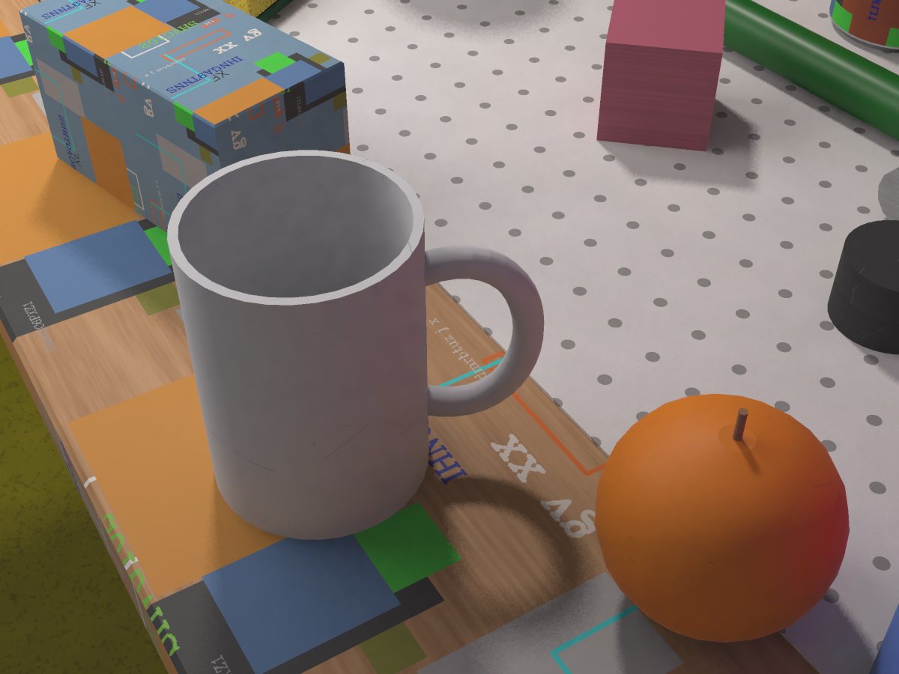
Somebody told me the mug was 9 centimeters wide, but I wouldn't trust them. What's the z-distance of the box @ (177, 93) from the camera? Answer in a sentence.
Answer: Relative to the camera, the box @ (177, 93) sits at a depth of 44.4 centimeters.
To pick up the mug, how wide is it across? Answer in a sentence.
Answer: The span of the mug from edge to edge is 10.5 centimeters.
